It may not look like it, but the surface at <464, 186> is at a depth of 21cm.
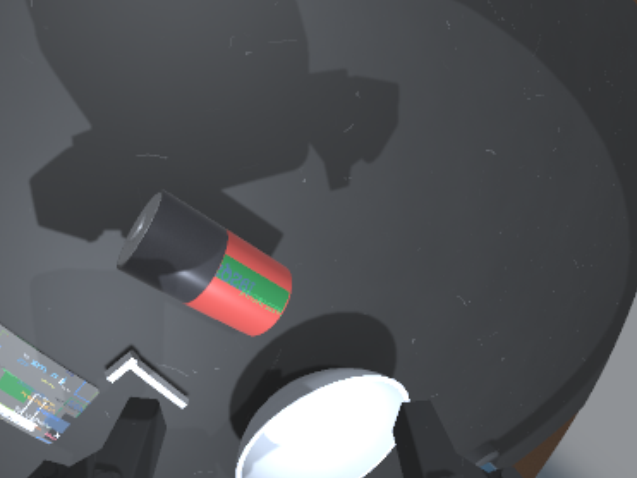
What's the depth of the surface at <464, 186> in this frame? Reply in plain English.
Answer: The depth is 21cm.
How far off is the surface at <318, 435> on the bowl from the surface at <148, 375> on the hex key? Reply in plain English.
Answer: It comes to 12.5cm.
